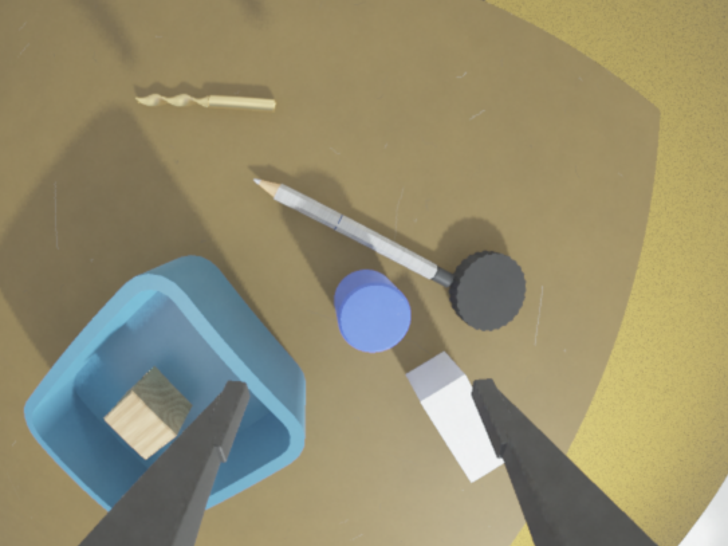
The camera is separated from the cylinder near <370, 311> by 7.5 in.
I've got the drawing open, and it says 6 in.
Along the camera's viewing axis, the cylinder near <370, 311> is 6 in out.
